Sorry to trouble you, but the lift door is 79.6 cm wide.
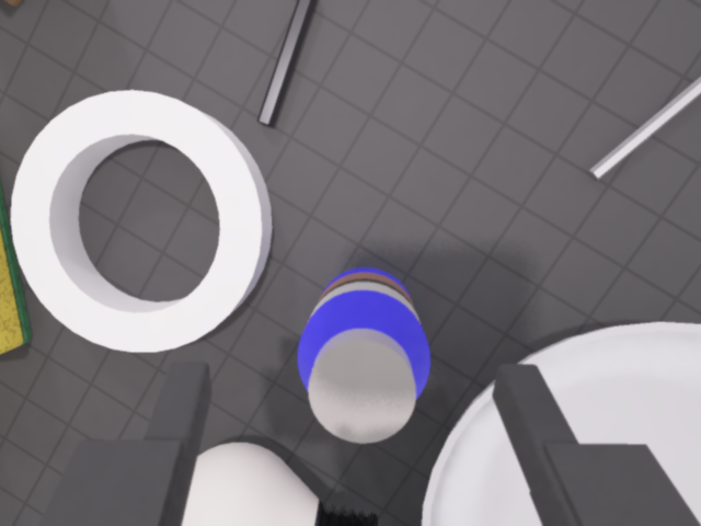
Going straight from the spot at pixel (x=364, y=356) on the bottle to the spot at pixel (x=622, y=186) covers 15.2 cm.
